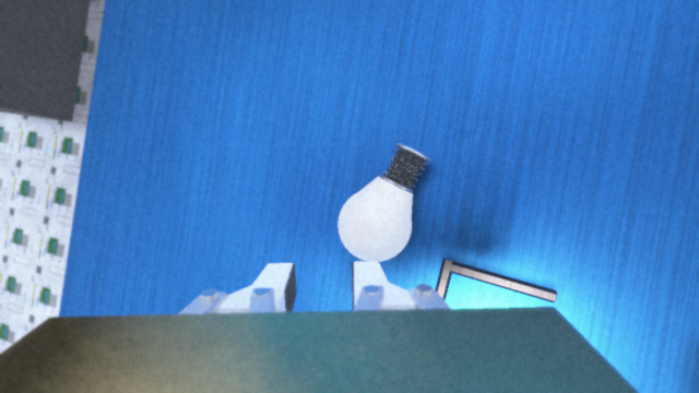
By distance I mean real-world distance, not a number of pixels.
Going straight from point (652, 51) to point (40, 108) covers 144 cm.
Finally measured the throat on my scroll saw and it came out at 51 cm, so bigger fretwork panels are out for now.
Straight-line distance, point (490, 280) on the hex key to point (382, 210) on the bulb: 6 cm.
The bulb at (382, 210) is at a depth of 16 cm.
